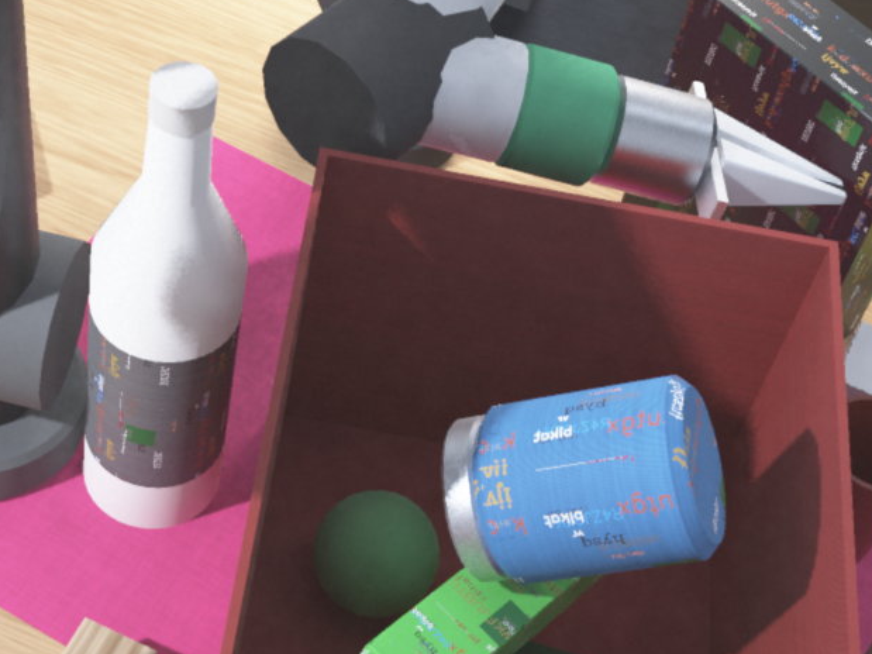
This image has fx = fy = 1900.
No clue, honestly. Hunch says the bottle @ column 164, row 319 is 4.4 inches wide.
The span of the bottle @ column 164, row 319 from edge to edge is 2.9 inches.
